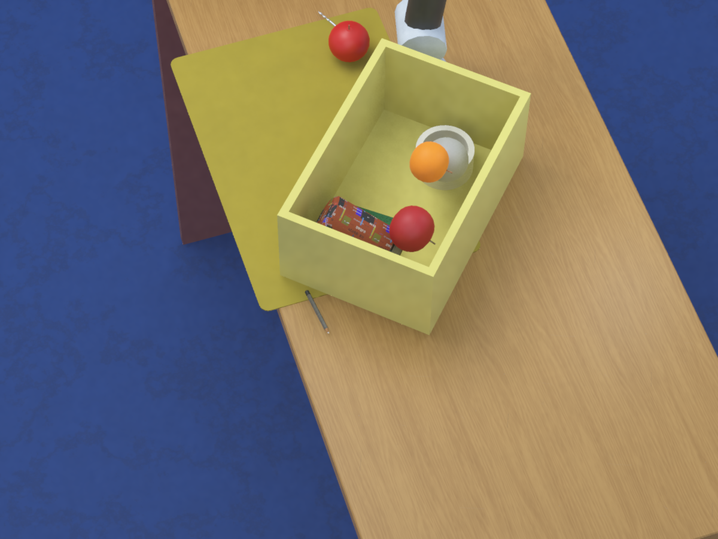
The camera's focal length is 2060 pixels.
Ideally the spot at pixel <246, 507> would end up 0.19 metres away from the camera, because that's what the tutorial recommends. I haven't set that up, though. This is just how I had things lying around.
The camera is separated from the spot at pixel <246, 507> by 4.07 metres.
